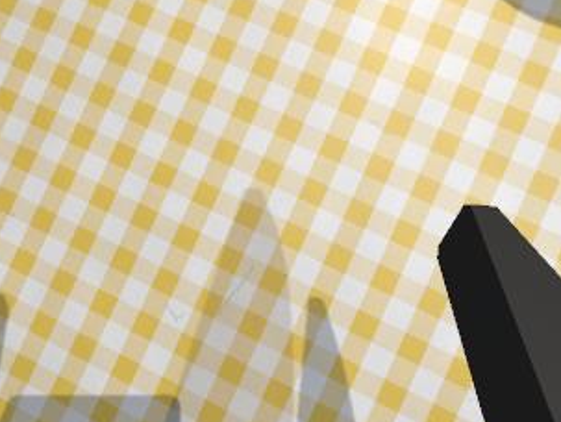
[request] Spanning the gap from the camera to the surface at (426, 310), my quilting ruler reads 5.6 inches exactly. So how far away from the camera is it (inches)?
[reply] 5.6 inches
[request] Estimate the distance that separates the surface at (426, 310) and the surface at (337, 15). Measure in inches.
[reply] 2.9 inches
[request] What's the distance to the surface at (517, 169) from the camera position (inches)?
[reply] 5.6 inches
